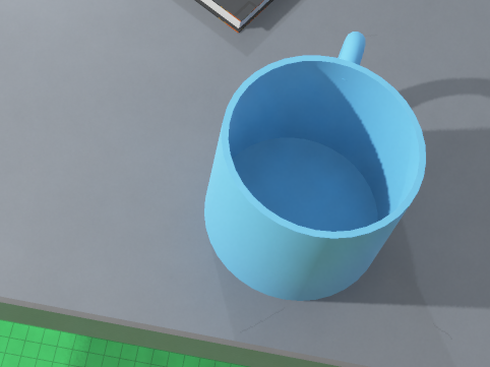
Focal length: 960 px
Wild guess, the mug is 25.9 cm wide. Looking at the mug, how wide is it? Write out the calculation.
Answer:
Distance ≈ 44.5 cm
Endpoints: (209, 239), (410, 108)
Apparent size = √((410 − 209)² + (239 − 108)²) = 240 px
Physical size = distance × apparent size ÷ focal length = 44.5 × 240 ÷ 960 = 11.1 cm
